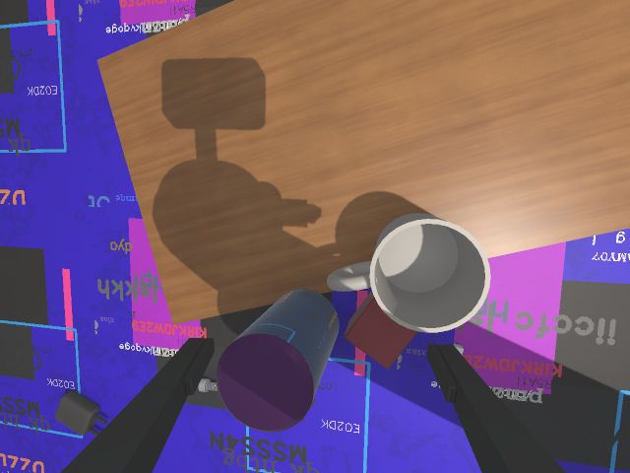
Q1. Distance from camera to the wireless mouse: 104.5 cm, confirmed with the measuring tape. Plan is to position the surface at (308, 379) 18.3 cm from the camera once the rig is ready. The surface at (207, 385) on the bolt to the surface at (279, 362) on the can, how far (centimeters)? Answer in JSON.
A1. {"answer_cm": 18.5}

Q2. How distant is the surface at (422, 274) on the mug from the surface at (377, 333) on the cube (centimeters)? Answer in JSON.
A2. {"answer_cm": 6.8}

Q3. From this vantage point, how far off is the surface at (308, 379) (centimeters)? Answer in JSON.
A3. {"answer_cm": 21.7}

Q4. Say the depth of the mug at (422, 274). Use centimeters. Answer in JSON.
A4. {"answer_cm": 31}

